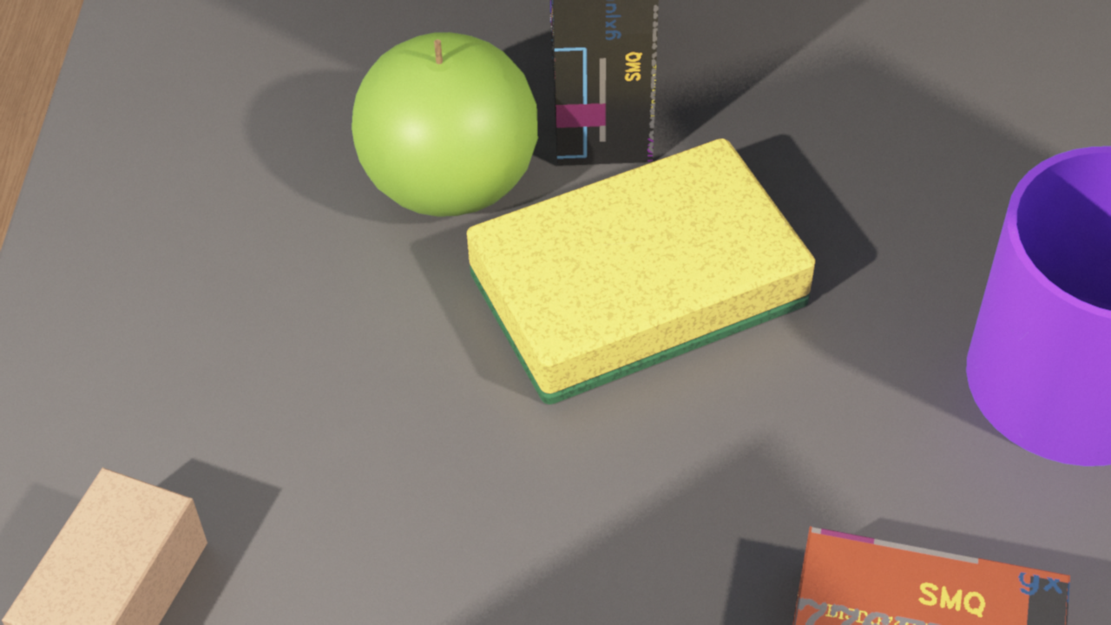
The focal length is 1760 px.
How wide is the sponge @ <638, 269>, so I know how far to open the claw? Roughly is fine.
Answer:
around 7 cm
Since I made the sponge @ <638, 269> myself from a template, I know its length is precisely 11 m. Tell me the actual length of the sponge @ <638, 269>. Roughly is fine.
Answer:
About 11 cm, going by the photo. Is 11 m a typo?
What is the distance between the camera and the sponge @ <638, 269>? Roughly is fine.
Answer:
around 64 cm
